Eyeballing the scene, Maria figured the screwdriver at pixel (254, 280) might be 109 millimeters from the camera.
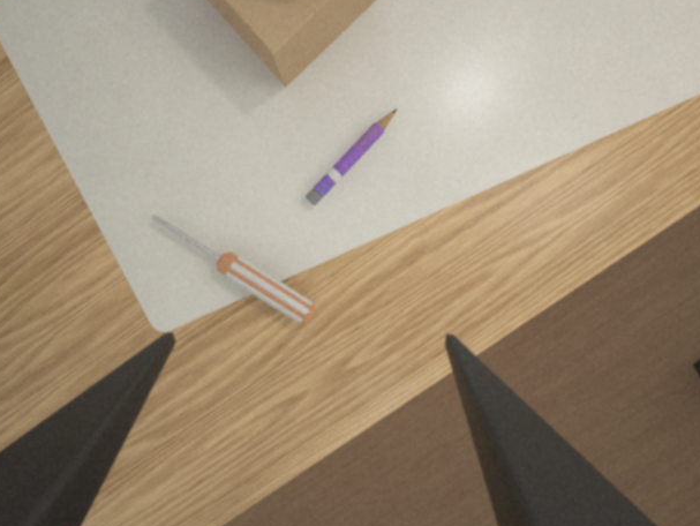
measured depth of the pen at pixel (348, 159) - 232 millimeters
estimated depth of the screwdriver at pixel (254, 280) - 231 millimeters
